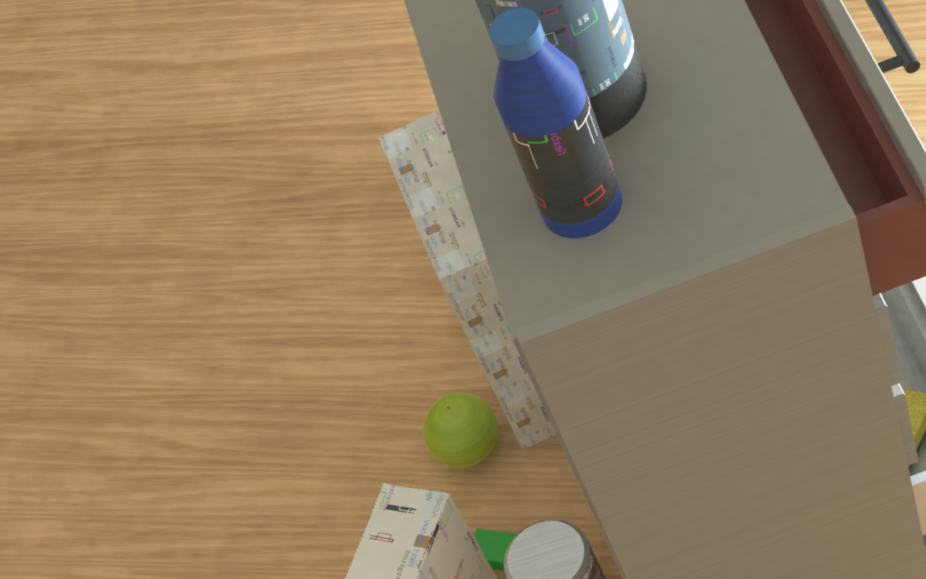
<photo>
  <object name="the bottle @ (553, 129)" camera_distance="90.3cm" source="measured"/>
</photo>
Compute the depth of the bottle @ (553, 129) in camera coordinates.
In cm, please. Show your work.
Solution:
Depth = 90.3 cm, as given
There's nothing to calculate: the depth is 90.3 cm.
